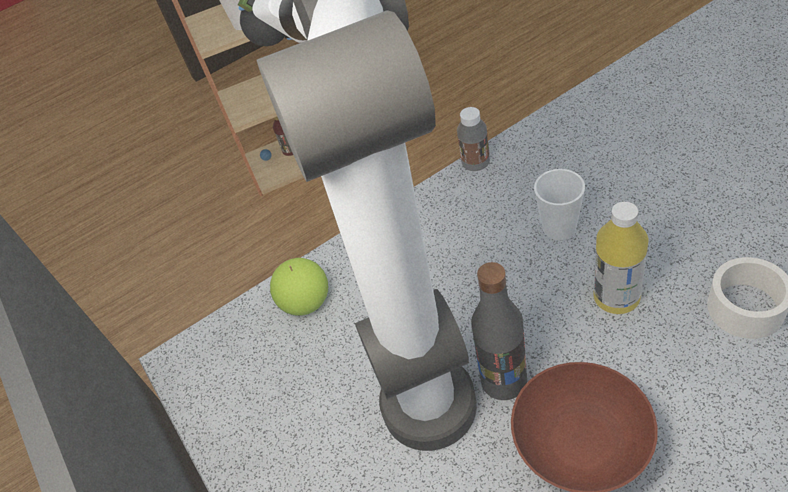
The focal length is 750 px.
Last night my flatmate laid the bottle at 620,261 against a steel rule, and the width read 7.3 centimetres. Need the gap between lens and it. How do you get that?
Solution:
Real size = 7.3 cm (from the question)
Edge pixels: (595, 256), (646, 259)
Apparent size = sqrt((646 - 595)**2 + (259 - 256)**2) = 51 px
Distance from the camera = focal length * real size / apparent size = 750 * 7.3 / 51 = 107.4 cm
